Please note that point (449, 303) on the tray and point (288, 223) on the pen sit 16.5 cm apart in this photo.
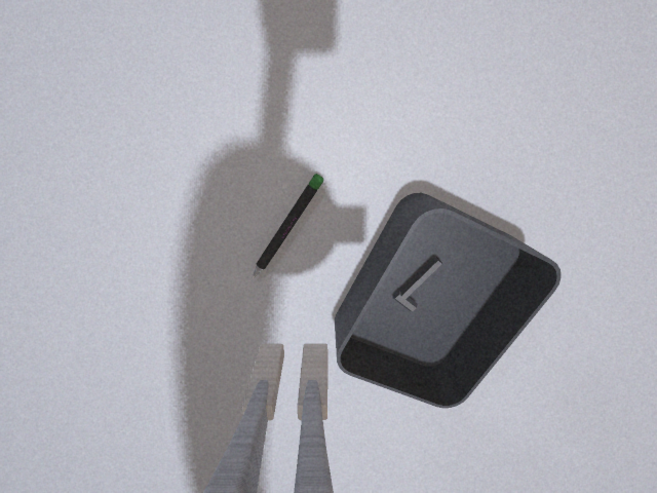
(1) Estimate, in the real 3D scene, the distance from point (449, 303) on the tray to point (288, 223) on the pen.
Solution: 16.5 cm
